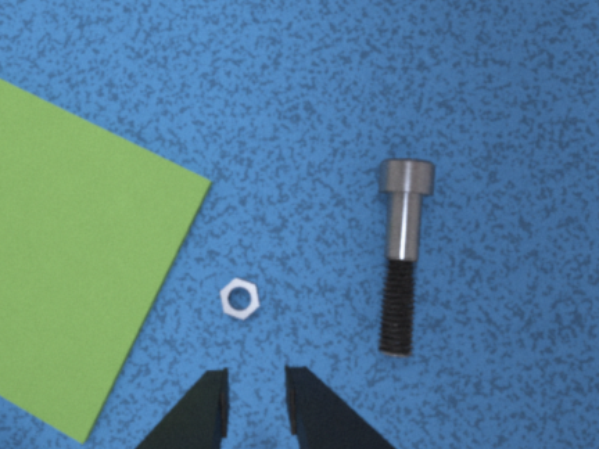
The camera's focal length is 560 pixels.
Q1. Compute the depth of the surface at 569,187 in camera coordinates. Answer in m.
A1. About 0.206 metres.

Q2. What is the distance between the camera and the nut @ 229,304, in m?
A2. About 0.204 metres.

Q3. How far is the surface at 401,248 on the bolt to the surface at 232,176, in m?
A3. About 0.067 metres.

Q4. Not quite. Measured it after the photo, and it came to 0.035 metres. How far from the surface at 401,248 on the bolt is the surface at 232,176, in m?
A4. 0.035 metres.

